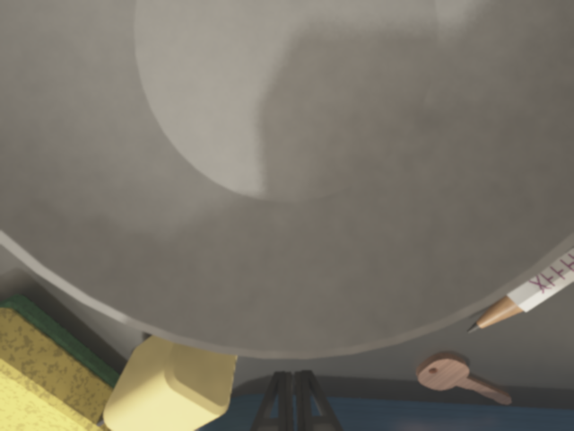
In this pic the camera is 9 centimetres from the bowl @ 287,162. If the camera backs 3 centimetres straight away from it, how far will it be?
Going by the figure you gave, it's 12 centimetres.
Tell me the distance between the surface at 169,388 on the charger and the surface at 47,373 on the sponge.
5.9 centimetres
